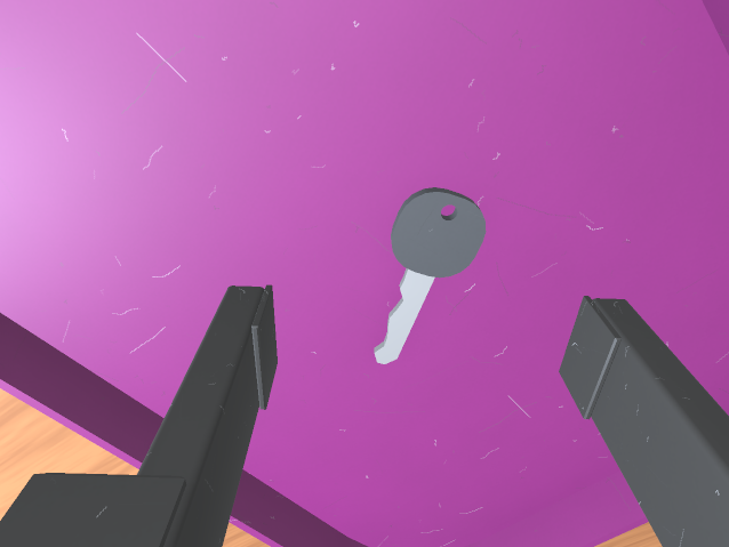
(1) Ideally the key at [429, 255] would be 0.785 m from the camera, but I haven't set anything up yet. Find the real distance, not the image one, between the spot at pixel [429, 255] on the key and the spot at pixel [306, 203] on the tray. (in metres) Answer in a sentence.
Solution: The 3D distance between the spot at pixel [429, 255] on the key and the spot at pixel [306, 203] on the tray comes to 0.033 metres.
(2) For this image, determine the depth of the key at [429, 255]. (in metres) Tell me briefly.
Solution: The key at [429, 255] sits 0.117 metres from the camera.
